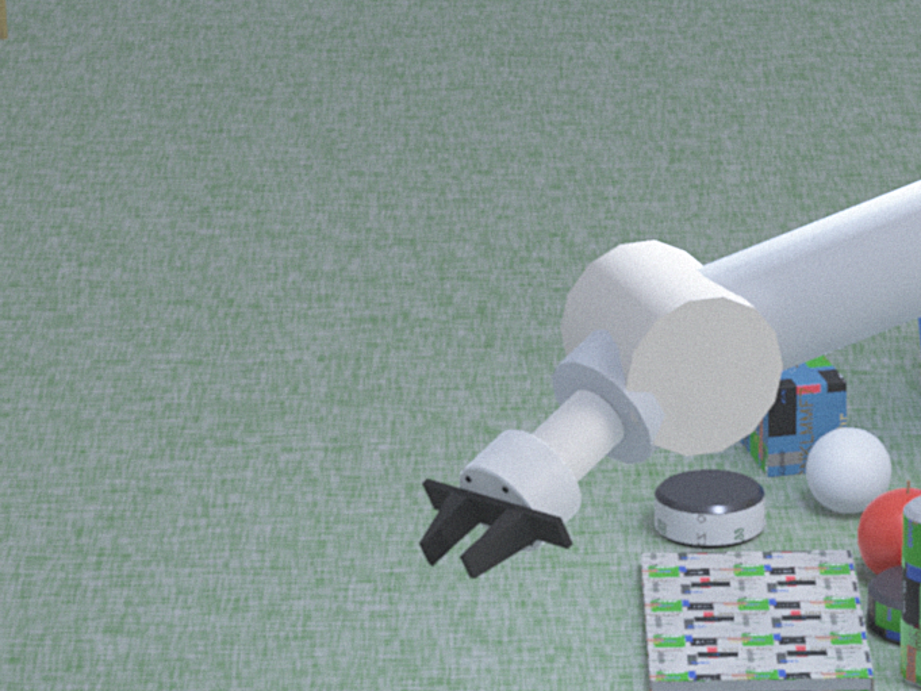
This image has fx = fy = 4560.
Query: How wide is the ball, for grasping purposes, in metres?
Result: 0.07
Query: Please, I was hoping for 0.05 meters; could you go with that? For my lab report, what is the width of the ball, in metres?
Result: 0.07
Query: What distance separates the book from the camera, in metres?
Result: 3.33
